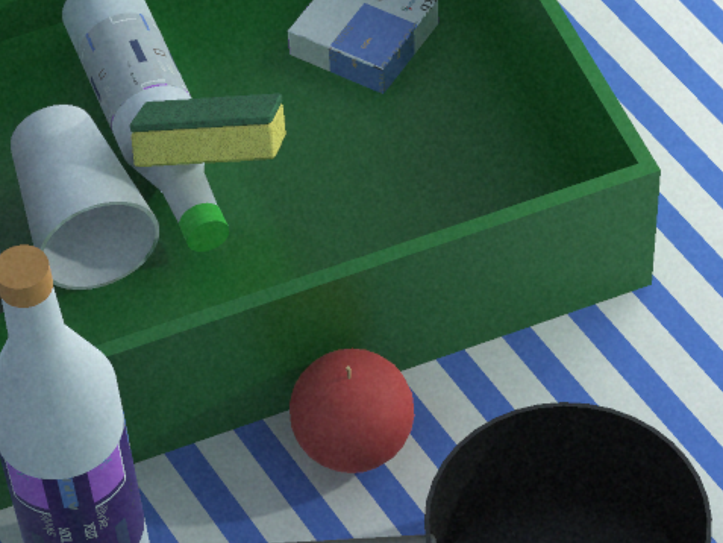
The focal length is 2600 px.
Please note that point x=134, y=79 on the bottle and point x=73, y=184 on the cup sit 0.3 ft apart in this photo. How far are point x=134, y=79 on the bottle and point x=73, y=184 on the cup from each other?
0.3 ft

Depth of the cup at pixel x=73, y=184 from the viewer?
Around 4.4 ft

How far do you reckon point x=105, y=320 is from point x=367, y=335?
Around 0.5 ft

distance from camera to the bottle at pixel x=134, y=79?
Around 4.6 ft

